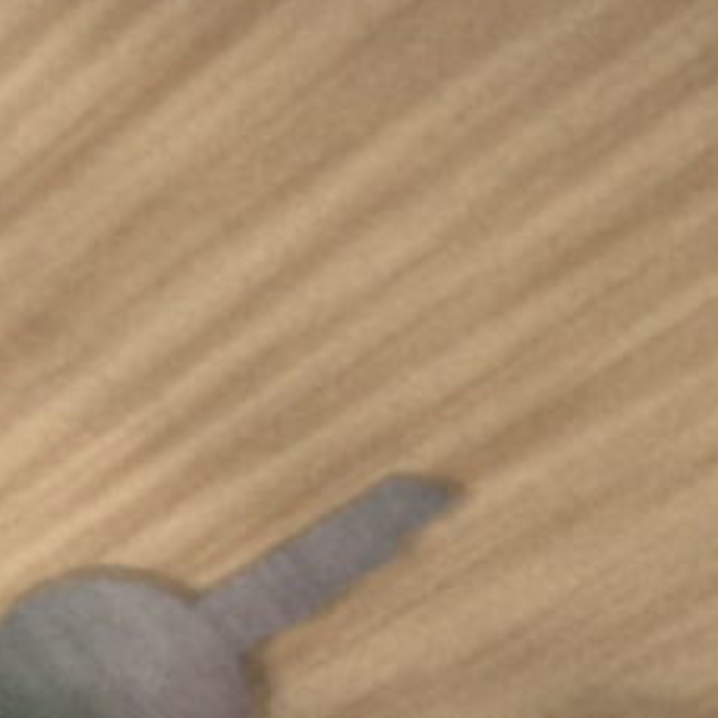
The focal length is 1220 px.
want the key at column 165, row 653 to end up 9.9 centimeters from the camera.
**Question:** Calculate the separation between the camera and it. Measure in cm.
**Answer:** about 11.2 centimetres

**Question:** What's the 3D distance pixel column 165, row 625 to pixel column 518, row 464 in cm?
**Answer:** about 3.5 centimetres

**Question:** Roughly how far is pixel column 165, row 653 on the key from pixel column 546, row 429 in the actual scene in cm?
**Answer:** about 4 centimetres

